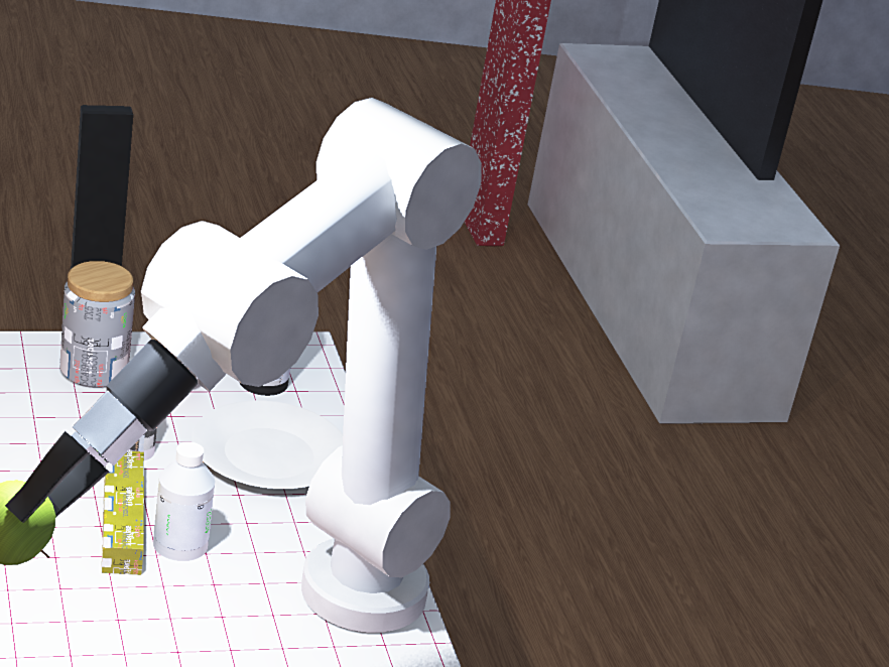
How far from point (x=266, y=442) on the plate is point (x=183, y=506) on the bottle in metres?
0.3 metres

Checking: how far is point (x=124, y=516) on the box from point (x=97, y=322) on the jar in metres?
0.3 metres

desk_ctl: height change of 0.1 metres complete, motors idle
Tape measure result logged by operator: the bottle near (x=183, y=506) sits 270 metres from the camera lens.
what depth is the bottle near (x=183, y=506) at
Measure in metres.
About 2.3 metres, going by the photo. Is 270 metres a typo?

